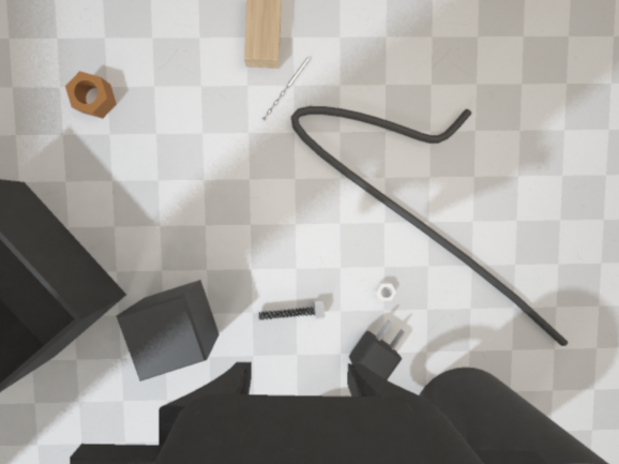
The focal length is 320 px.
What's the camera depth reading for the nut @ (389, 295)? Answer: Its depth is about 24.8 centimeters.
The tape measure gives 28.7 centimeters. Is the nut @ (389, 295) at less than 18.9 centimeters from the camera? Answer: no
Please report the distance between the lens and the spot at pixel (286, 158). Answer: The camera is 27.4 centimeters from the spot at pixel (286, 158).
